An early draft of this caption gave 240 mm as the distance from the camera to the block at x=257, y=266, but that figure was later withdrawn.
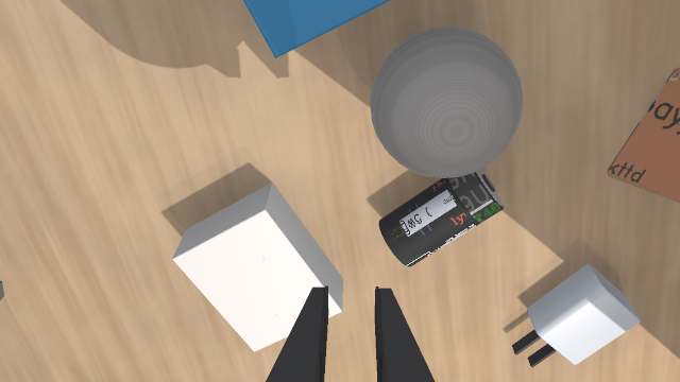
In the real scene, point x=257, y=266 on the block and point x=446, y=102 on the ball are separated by 118 mm, point to point.
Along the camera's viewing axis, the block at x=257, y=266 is 259 mm out.
